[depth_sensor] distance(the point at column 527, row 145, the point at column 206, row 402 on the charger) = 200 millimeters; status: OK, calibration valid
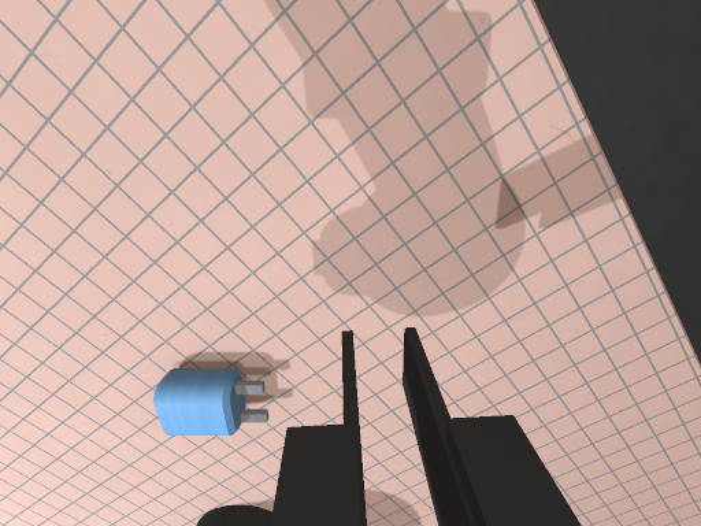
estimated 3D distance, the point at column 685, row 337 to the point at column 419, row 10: 220 millimeters
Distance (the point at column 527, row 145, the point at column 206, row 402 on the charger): 200 millimeters
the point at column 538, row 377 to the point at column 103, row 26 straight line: 271 millimeters
